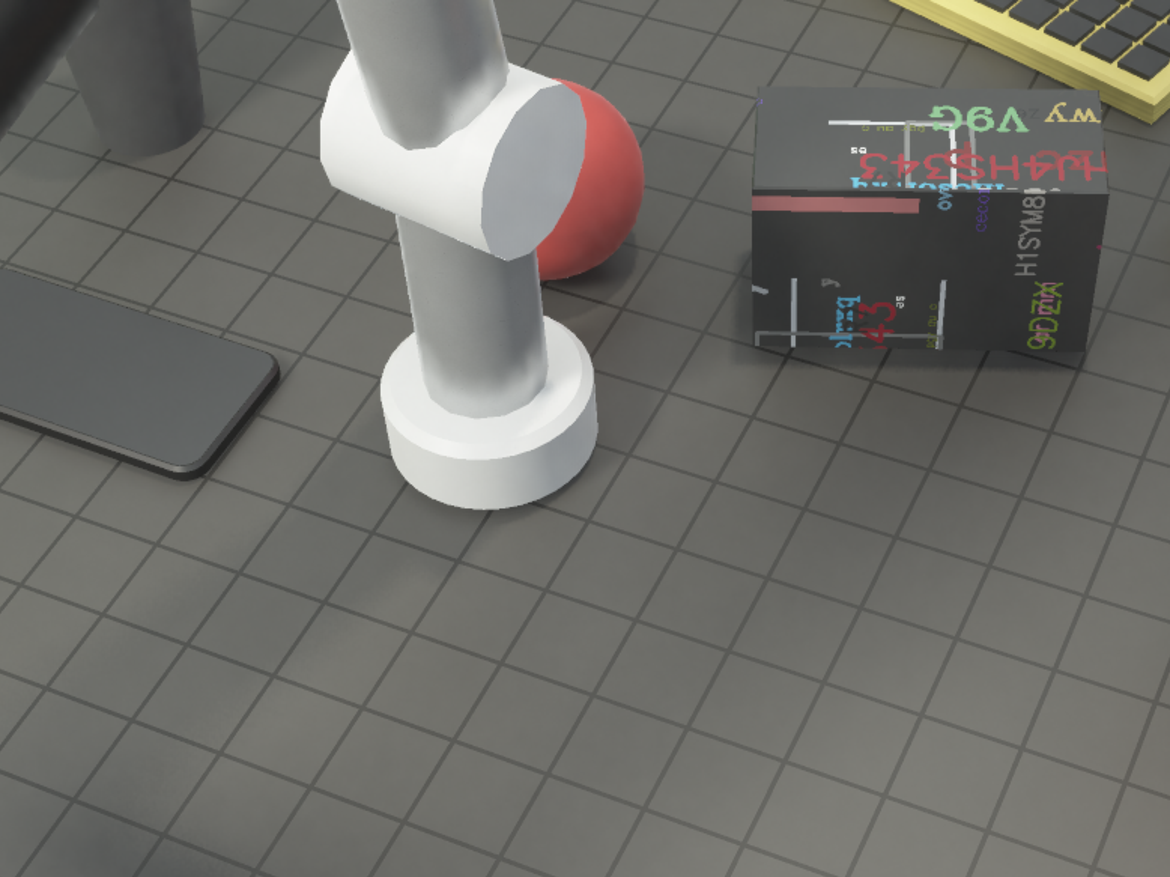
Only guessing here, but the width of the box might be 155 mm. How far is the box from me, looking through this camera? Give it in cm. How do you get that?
Real size ≈ 12.8 cm
Edges: (752, 217), (1104, 221)
Size in pixels = √((1104 - 752)² + (221 - 217)²) = 352 px
Focal length ≈ 2220 px
Distance from the camera = focal length × real size / size in pixels = 2220 × 12.8 / 352 = 80.7 cm
